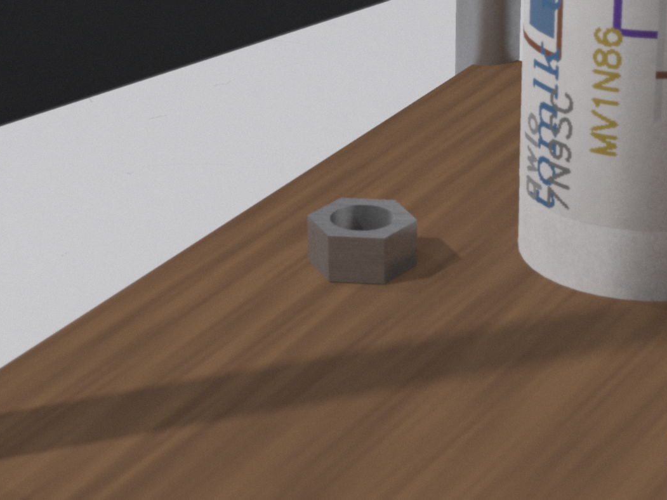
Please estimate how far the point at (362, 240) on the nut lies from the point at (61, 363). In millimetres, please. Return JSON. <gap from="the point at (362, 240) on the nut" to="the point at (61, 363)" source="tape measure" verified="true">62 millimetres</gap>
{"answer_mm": 62}
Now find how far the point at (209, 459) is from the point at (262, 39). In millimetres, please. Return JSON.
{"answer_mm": 2659}
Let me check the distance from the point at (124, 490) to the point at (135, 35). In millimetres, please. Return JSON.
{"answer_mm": 2694}
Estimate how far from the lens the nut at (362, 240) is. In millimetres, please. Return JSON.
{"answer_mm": 428}
